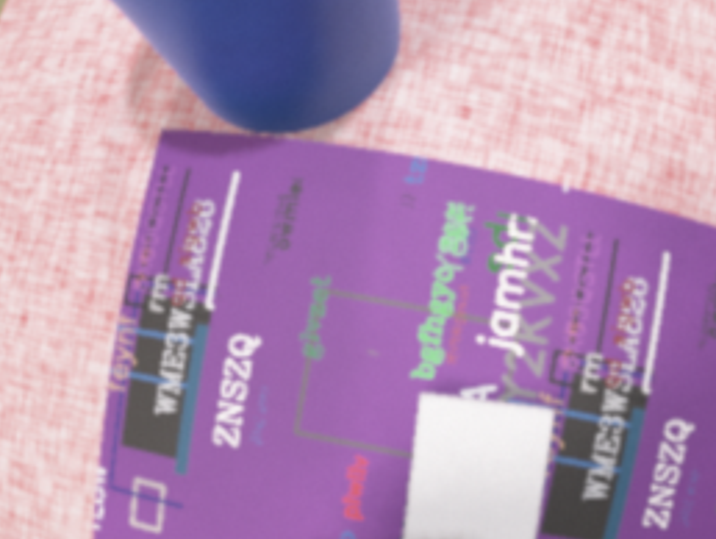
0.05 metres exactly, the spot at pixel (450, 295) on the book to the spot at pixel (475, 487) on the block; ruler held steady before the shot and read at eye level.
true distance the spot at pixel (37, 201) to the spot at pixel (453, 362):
0.15 metres
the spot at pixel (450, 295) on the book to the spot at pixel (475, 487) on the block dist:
0.05 metres
